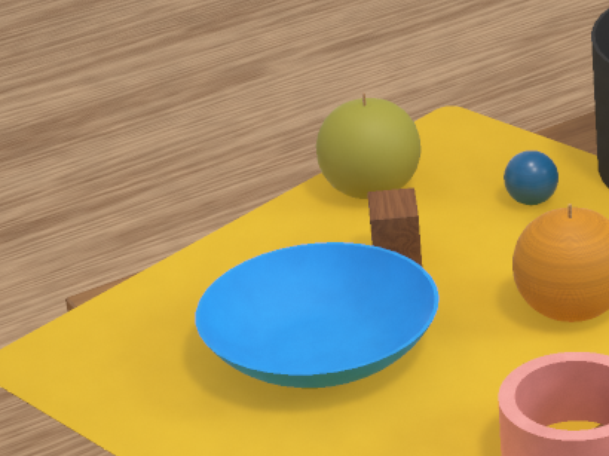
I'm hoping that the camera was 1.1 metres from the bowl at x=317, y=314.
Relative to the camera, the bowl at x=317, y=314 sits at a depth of 1.43 metres.
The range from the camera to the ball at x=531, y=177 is 1.51 metres.
